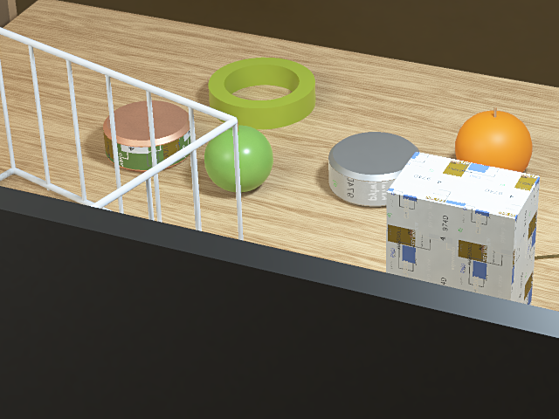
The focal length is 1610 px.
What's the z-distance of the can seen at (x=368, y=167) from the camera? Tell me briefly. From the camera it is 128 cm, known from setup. Depth: 128 cm.
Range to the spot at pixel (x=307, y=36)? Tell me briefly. 301.2 cm from the camera.
